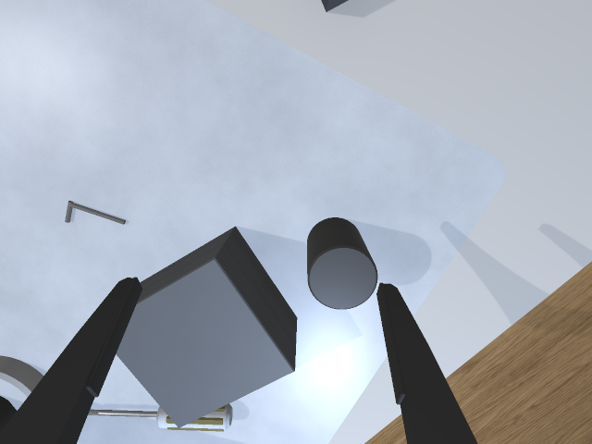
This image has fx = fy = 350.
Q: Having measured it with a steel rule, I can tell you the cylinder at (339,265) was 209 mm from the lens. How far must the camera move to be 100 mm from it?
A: It works out to 109 mm.
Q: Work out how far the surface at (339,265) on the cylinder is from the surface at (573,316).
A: 1460 mm
